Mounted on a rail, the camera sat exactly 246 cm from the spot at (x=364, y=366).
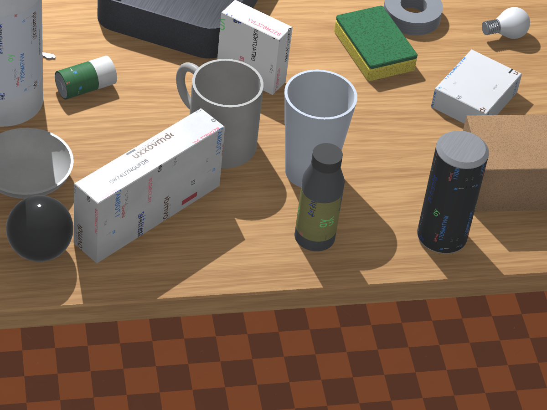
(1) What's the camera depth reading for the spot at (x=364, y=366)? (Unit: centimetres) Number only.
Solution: 246
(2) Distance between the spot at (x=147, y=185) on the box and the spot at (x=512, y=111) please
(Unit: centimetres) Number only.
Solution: 47
